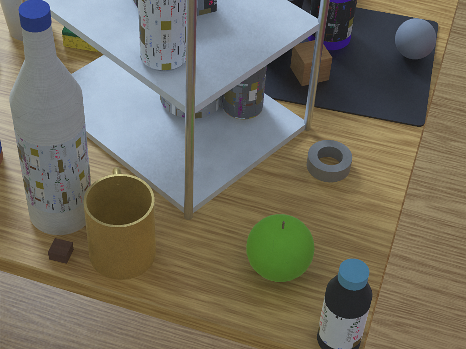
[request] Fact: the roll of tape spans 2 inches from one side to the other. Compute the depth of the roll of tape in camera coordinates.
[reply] 43.7 inches
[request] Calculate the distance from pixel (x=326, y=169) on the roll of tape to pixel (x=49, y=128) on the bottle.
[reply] 13.3 inches
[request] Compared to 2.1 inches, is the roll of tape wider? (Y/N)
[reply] N
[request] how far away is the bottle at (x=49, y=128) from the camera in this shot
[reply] 36.7 inches
